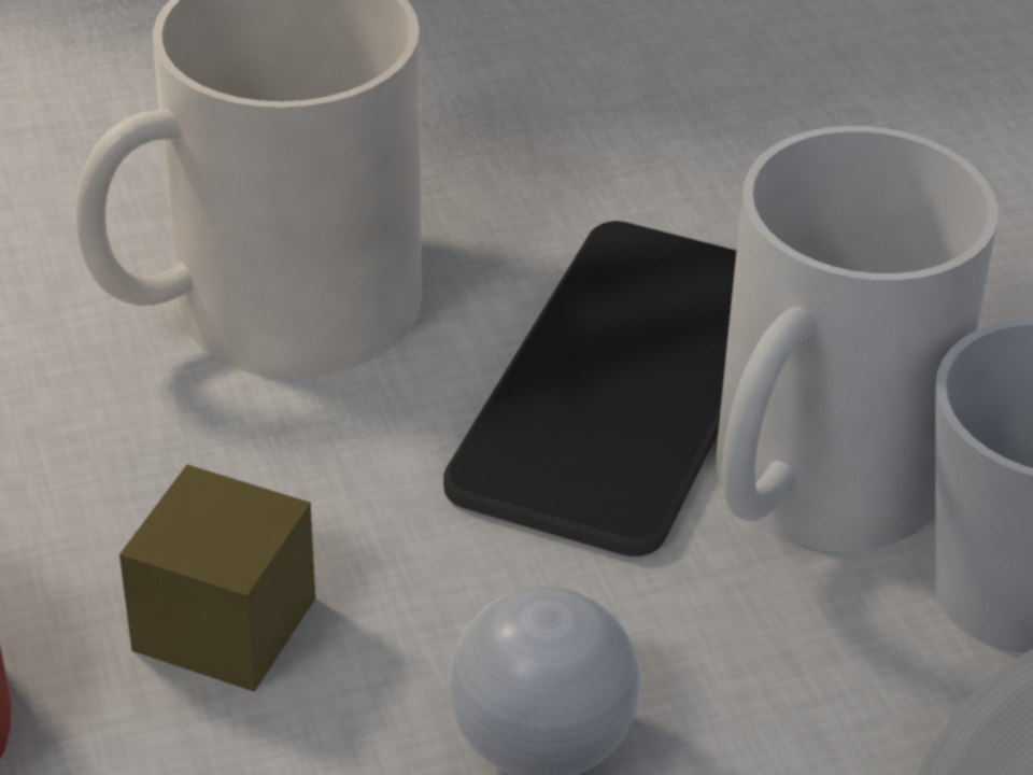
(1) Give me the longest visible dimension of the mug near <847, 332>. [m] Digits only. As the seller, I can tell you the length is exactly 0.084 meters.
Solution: 0.084
